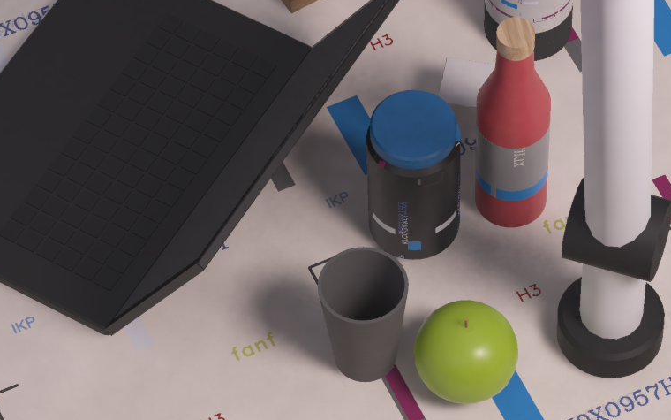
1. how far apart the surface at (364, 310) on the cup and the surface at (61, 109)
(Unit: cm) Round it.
34 centimeters.
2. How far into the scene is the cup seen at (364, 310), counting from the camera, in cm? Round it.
285 centimeters.
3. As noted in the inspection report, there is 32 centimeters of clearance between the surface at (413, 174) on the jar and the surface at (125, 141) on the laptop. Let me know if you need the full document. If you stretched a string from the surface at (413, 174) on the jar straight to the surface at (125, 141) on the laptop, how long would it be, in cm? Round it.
32 centimeters.
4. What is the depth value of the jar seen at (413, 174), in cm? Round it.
307 centimeters.
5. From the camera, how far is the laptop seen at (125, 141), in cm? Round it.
325 centimeters.
